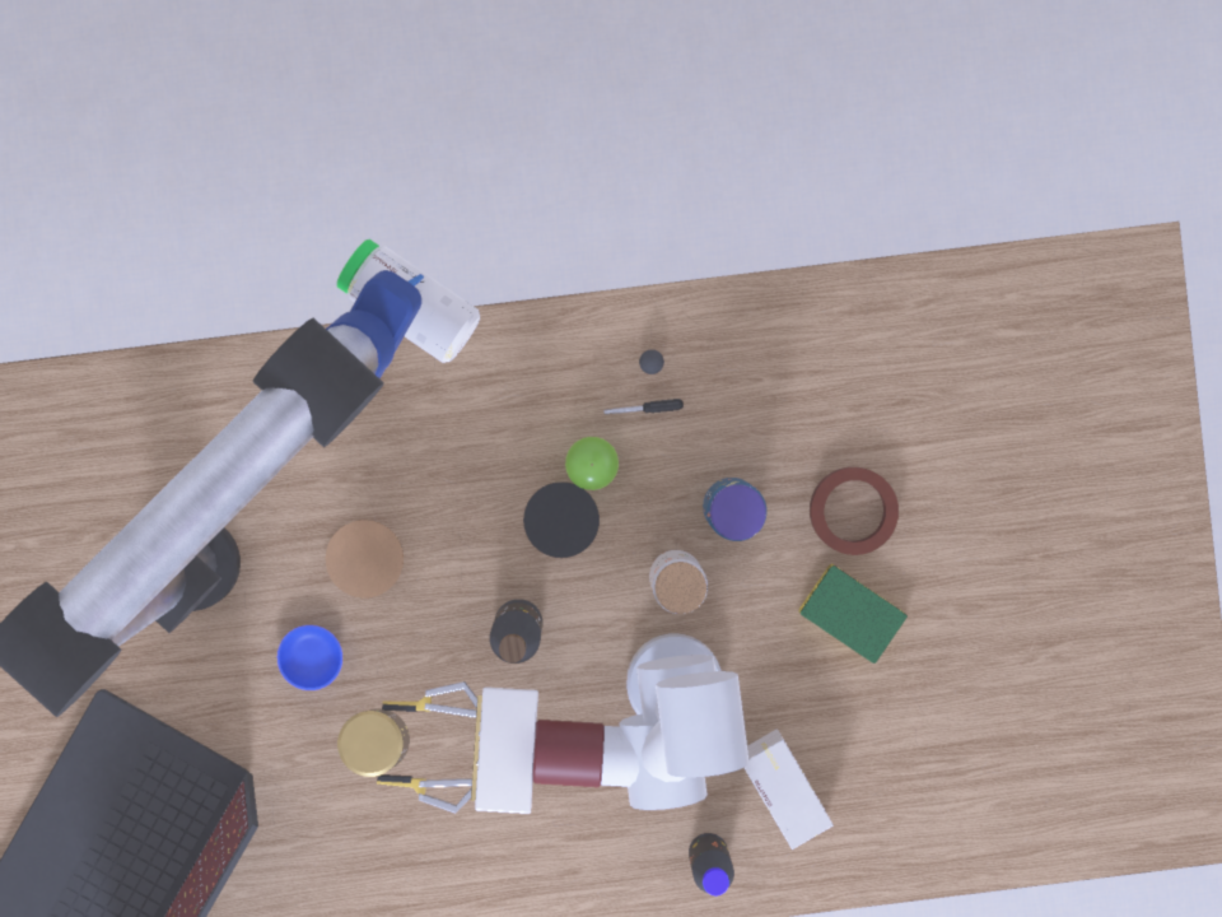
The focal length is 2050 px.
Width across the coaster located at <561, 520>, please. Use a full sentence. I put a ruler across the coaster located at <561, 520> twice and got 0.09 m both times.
The width of the coaster located at <561, 520> is 0.09 m.
